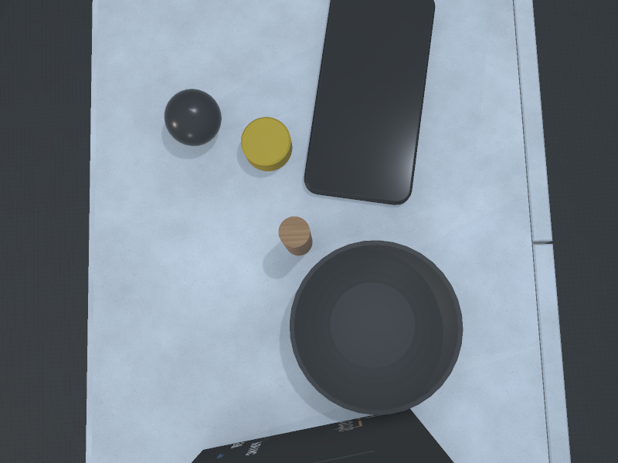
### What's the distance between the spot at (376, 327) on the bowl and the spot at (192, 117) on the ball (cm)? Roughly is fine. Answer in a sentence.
The straight-line distance between the spot at (376, 327) on the bowl and the spot at (192, 117) on the ball is 19 cm.

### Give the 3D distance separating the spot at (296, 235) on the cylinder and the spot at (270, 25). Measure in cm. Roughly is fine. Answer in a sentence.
The distance from the spot at (296, 235) on the cylinder to the spot at (270, 25) is 18 cm.

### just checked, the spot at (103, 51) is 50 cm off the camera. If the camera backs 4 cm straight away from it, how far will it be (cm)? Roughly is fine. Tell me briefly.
That comes to 54 cm.

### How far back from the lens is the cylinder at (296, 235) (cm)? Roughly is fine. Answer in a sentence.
The distance between the lens and the cylinder at (296, 235) is 41 cm.

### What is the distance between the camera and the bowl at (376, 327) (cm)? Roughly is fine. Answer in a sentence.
Along the camera's viewing axis, the bowl at (376, 327) is 46 cm out.

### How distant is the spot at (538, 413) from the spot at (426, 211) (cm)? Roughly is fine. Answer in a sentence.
The segment joining the spot at (426, 211) and the spot at (538, 413) has a length of 17 cm.

